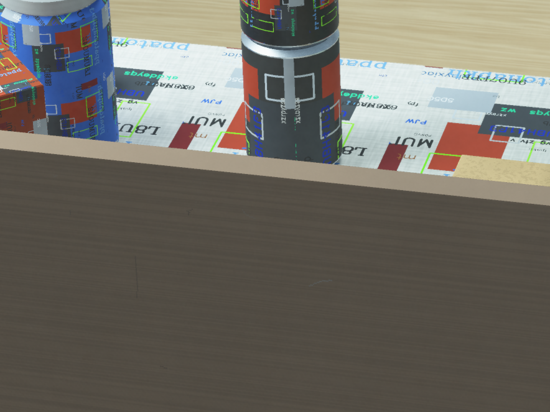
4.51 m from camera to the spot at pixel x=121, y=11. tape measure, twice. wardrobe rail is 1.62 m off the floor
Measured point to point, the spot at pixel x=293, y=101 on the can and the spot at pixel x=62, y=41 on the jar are 0.18 m apart.
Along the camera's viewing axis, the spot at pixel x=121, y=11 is 4.51 m out.
